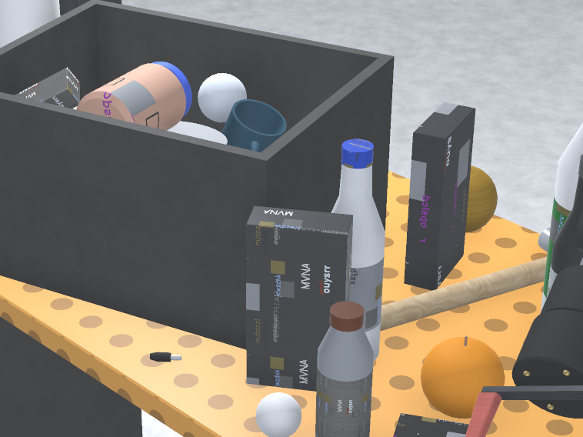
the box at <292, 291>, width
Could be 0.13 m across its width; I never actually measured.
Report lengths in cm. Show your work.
Depth ≈ 132.9 cm
Opposite edges: (246, 297), (349, 301)
Apparent size = √((349 − 246)² + (301 − 297)²) = 103 px
Focal length ≈ 1410 px
True size = depth × apparent size / focal length = 132.9 × 103 / 1410 = 9.7 cm
